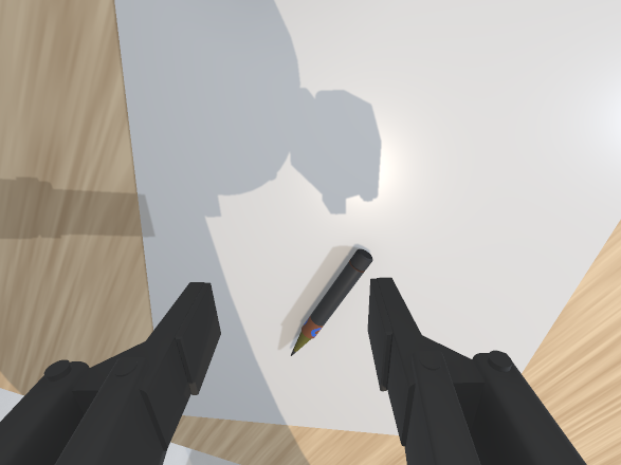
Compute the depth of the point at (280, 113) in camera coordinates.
5.5 in

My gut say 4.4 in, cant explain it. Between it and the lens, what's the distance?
5.5 in

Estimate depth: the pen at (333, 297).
6.9 in

